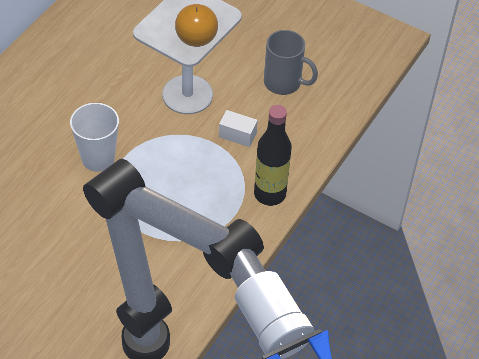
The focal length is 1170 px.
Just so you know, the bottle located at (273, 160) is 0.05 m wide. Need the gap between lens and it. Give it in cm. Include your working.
Actual span ≈ 5.0 cm (from the question)
Edge pixels: (257, 153), (290, 157)
Apparent span = √((290 - 257)² + (157 - 153)²) = 33 px
Depth = focal length × actual span / apparent span = 1170 × 5.0 / 33 = 177.3 cm
